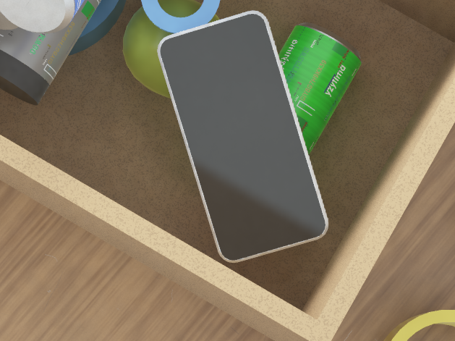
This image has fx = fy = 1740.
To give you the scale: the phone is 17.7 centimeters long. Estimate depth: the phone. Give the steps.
Physical span: about 17.7 cm (your figure)
Opposite edges: (208, 23), (277, 250)
Span in pixels = sqrt((277 - 208)^2 + (250 - 23)^2) = 237 px
Depth = focal length * physical span / span in pixels = 1740 * 17.7 / 237 = 129.9 cm
